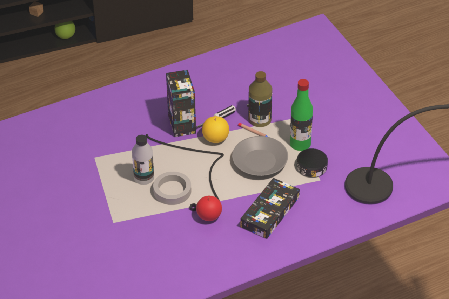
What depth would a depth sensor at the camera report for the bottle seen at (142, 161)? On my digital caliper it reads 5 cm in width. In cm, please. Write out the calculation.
True size = 5.0 cm, as given
Edges: (132, 160), (153, 159)
Size in the image = sqrt((153 - 132)**2 + (160 - 159)**2) = 21 px
Focal length ~ 1340 px
Distance from the camera = focal length * true size / size in the image = 1340 * 5.0 / 21 = 319.0 cm
